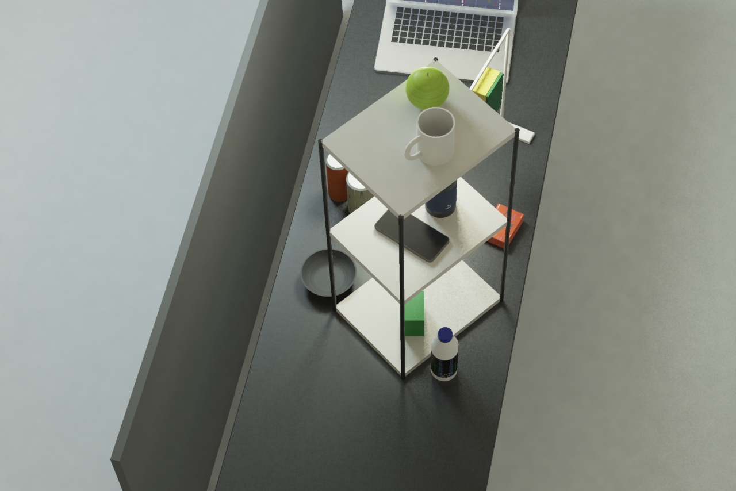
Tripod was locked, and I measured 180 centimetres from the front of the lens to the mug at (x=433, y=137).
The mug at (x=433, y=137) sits 180 centimetres from the camera.
